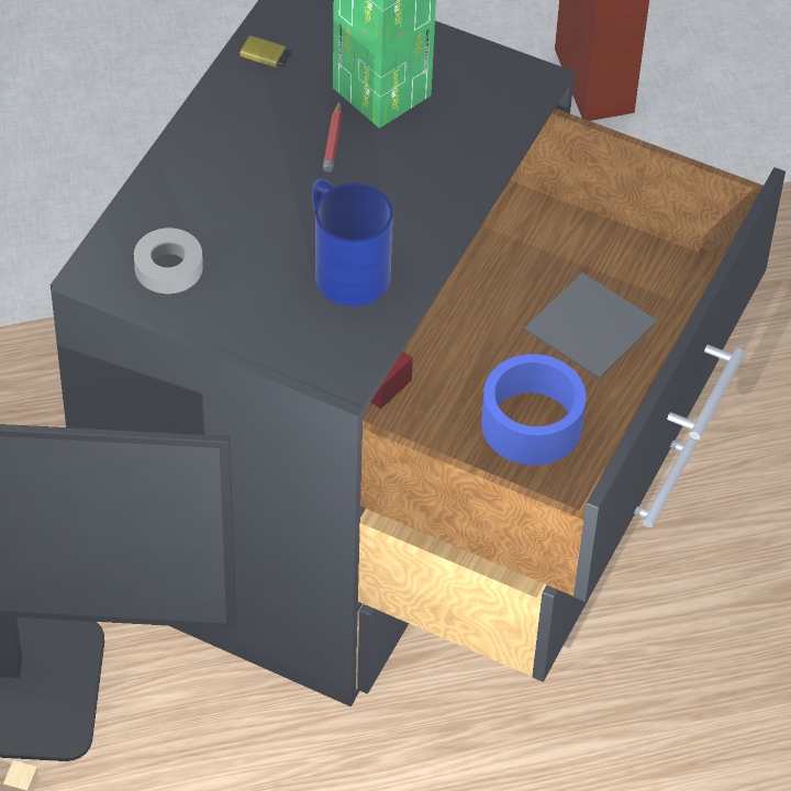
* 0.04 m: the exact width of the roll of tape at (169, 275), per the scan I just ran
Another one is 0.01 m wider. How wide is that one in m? 0.05
